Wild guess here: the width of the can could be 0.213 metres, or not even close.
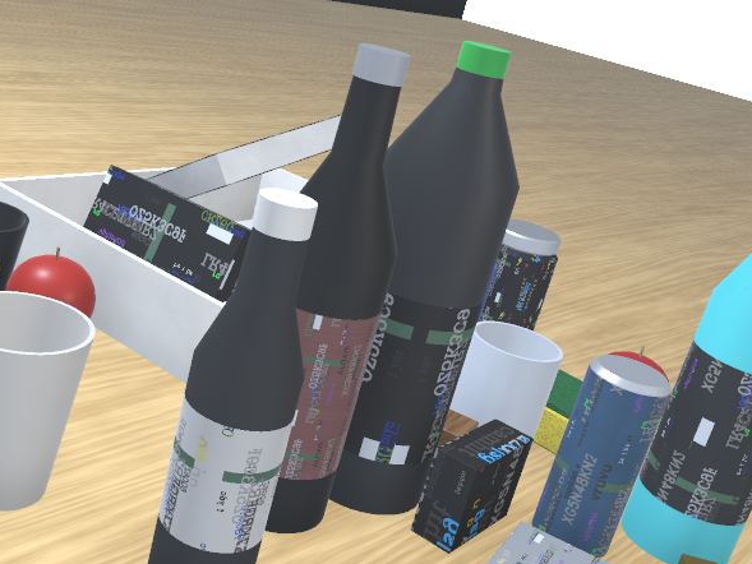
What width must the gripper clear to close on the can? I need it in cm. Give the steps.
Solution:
Distance ≈ 67.9 cm
Edges: (564, 437), (639, 468)
Span in pixels = √((639 − 564)² + (468 − 437)²) = 81 px
Focal length ≈ 1030 px
Physical span = distance × span in pixels / focal length = 67.9 × 81 / 1030 = 5.3 cm
